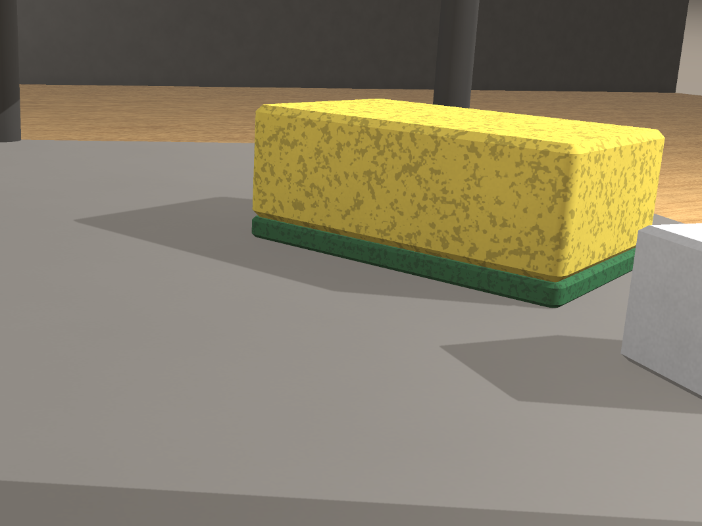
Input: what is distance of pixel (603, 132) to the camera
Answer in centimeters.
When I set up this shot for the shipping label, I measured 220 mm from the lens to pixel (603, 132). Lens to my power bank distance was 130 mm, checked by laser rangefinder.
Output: 22 cm.
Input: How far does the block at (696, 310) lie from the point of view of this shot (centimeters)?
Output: 15.2 cm.
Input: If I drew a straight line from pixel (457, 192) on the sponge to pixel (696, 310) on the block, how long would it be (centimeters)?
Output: 6.9 cm.
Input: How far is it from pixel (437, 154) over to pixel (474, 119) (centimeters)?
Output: 3 cm.
